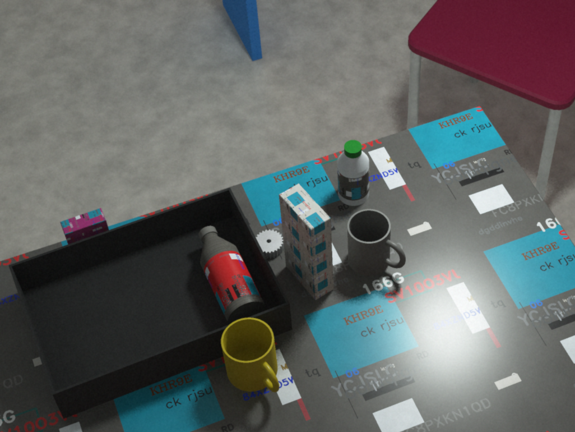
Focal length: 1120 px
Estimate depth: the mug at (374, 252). 1.82 m
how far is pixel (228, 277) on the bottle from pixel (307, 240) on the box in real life 0.15 m
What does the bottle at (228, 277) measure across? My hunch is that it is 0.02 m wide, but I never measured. 0.06 m
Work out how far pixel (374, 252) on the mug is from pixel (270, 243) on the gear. 0.19 m
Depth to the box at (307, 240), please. 1.73 m
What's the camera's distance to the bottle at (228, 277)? 1.79 m
